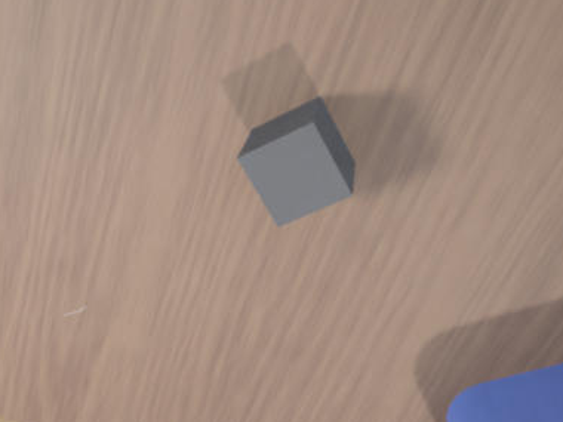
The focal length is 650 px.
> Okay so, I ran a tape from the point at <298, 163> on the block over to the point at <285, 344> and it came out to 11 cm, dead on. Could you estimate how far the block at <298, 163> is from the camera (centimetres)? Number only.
23
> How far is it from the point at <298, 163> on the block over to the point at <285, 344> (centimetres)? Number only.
11
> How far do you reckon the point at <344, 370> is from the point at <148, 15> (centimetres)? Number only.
18.1
